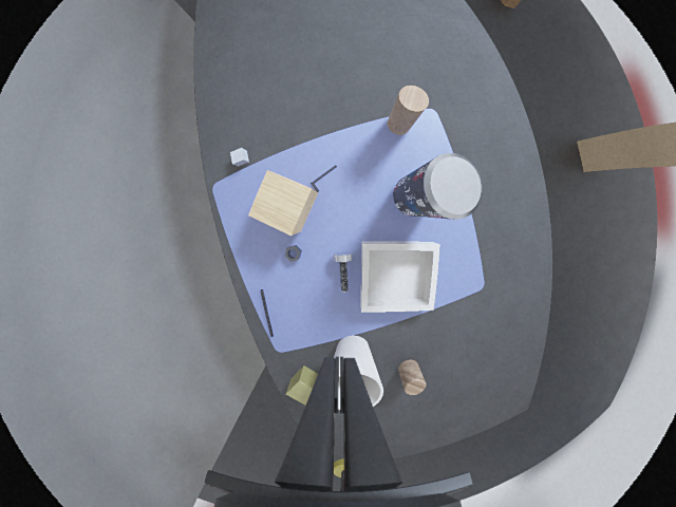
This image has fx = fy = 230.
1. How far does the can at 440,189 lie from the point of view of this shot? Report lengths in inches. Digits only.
6.2
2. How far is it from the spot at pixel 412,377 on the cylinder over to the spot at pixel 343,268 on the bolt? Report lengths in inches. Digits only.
7.3
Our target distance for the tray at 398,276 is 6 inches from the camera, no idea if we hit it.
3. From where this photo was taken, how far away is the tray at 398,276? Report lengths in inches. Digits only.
12
